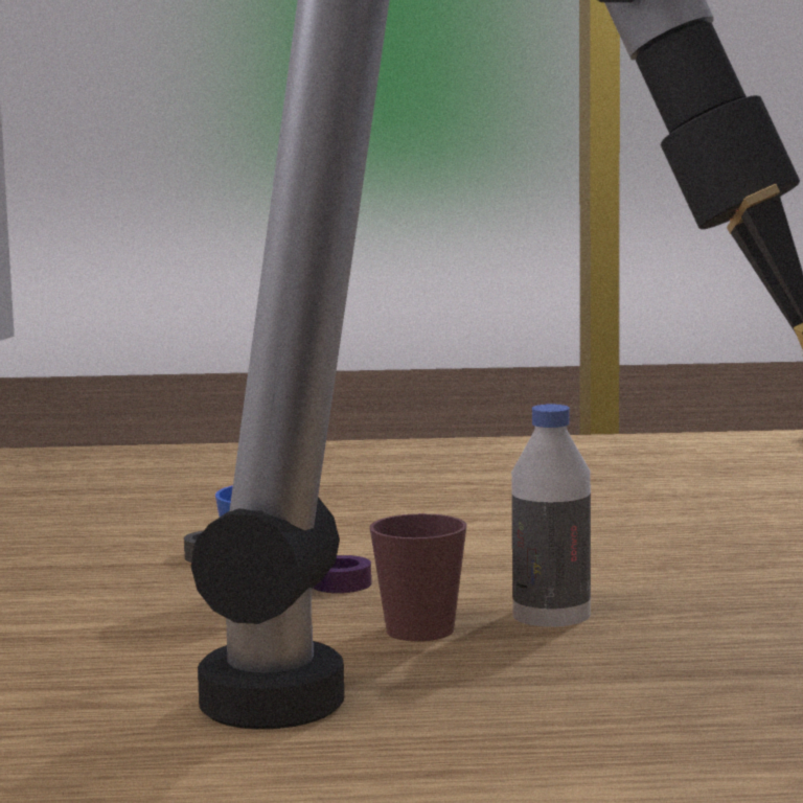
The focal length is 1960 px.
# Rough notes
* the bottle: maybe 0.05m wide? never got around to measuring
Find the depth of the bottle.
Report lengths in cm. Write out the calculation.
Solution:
True span ~ 6.3 cm
Opposite edges: (511, 515), (590, 515)
Apparent span = 590 - 511 = 79 px
Distance = focal length * true span / apparent span = 1960 * 6.3 / 79 = 156.3 cm
